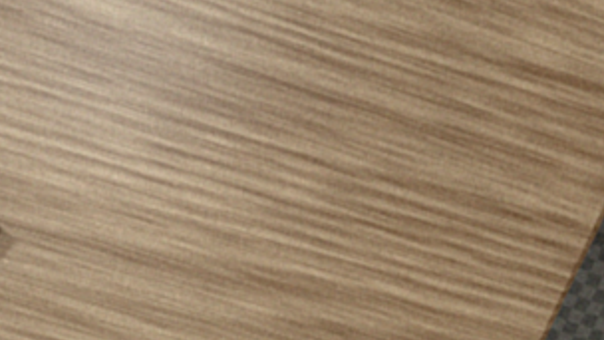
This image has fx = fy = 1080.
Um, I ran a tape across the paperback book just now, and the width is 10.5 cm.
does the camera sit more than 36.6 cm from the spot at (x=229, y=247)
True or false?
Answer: false
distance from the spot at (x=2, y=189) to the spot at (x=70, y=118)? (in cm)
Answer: 2.4 cm
